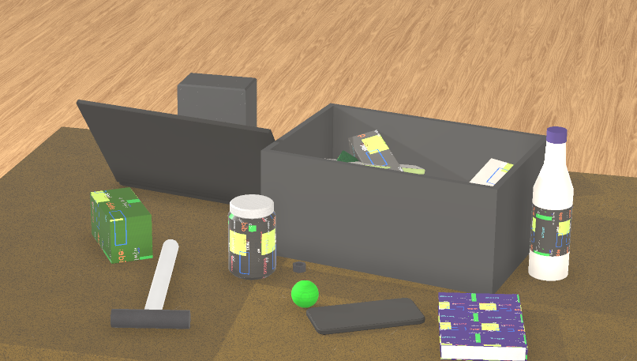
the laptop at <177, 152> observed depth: 2.71m
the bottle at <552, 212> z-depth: 2.46m
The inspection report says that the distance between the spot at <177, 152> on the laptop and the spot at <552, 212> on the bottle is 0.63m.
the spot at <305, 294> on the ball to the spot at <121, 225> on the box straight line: 0.33m
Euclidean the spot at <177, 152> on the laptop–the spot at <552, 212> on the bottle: 0.63m
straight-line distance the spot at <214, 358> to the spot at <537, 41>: 3.97m
